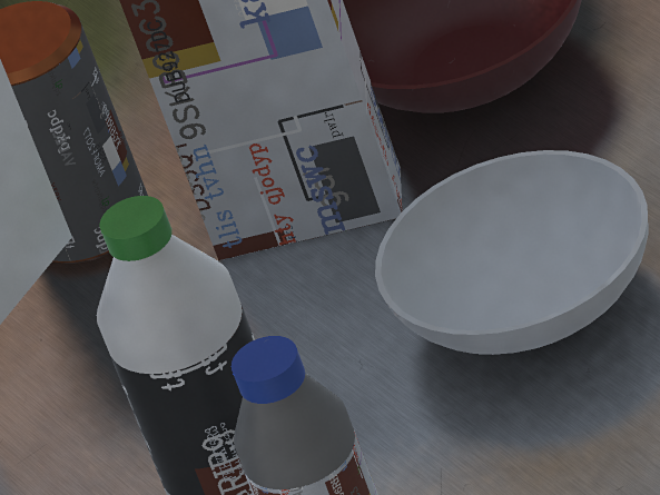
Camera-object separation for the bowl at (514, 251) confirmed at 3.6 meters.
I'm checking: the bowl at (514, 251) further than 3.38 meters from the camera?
yes
